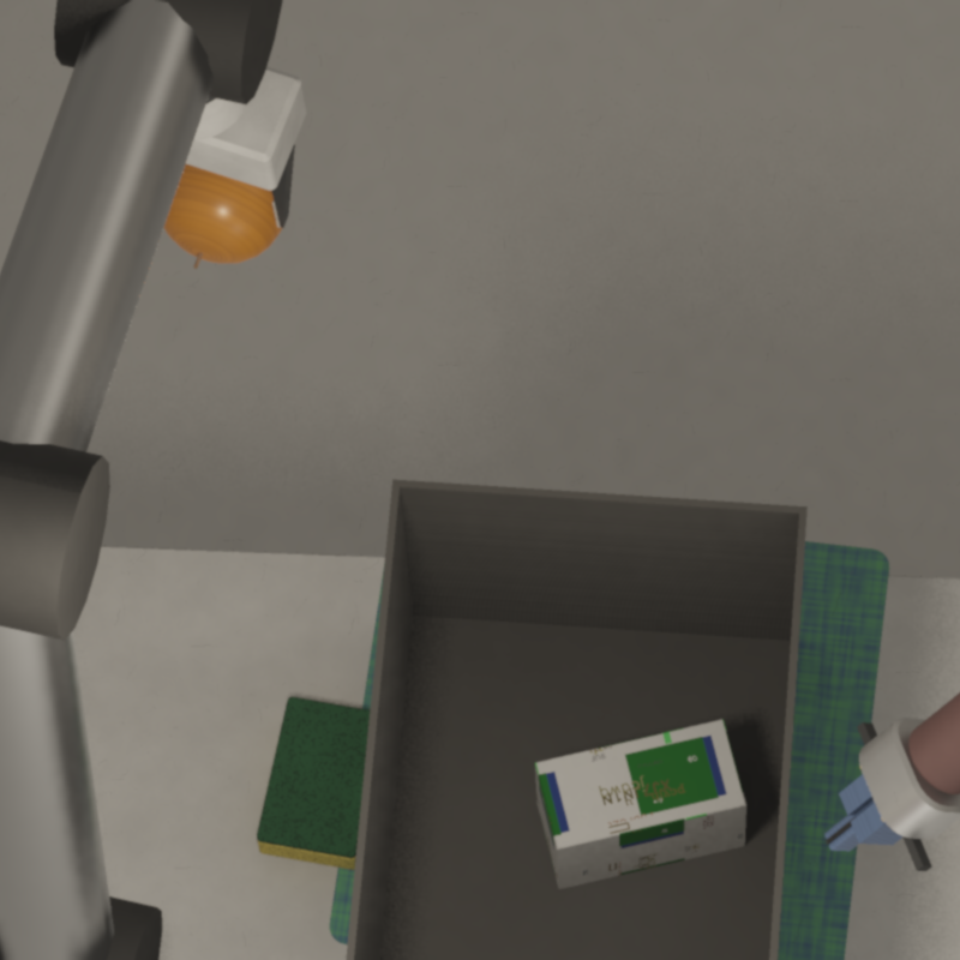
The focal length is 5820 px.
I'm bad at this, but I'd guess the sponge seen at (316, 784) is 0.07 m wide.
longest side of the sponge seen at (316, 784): 0.11 m
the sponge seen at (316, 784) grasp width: 0.06 m
